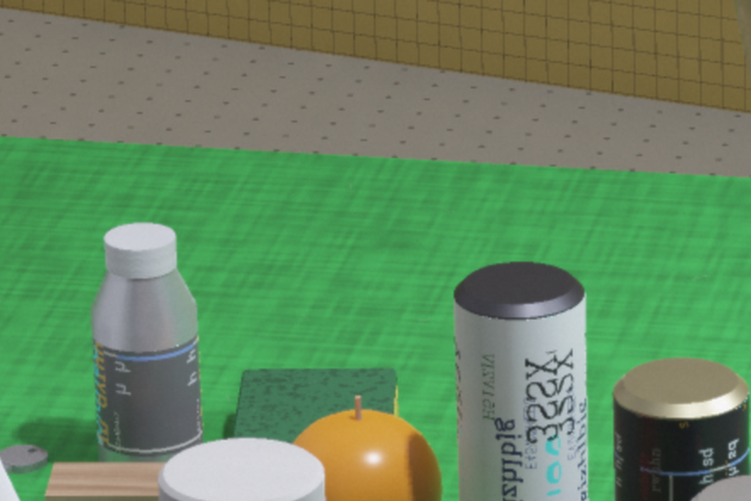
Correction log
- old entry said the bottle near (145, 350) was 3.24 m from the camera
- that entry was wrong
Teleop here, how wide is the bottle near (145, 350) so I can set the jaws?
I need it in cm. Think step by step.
Distance from the camera ≈ 252.1 cm
Edge pixels: (92, 346), (197, 340)
Span in the image = √((197 - 92)² + (346 - 340)²) = 105 px
Focal length ≈ 5940 px
True span = distance from the camera × span in the image / focal length = 252.1 × 105 / 5940 = 4.5 cm
